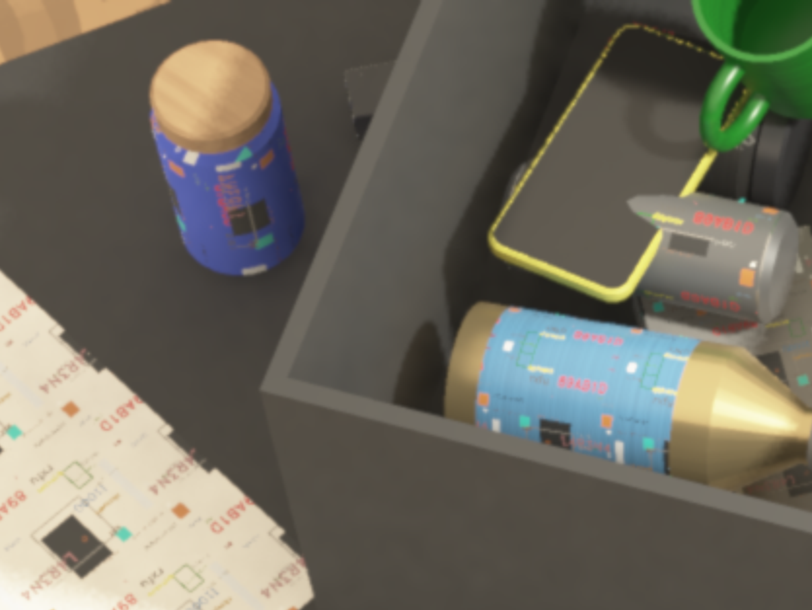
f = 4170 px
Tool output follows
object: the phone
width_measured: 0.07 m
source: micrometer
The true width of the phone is 0.07 m.
